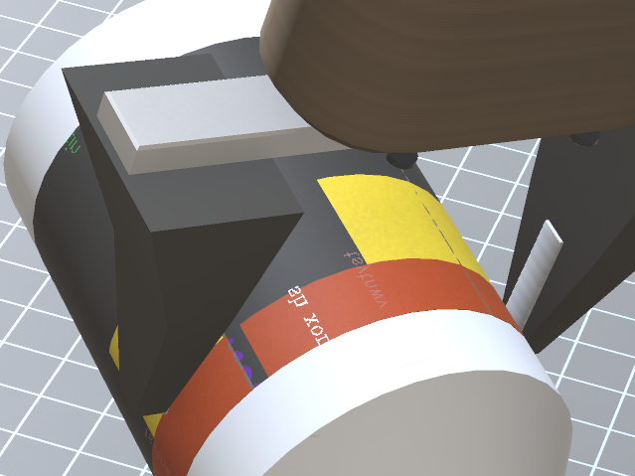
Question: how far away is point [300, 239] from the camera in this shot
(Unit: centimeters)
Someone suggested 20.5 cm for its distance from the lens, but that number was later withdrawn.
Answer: 53.4

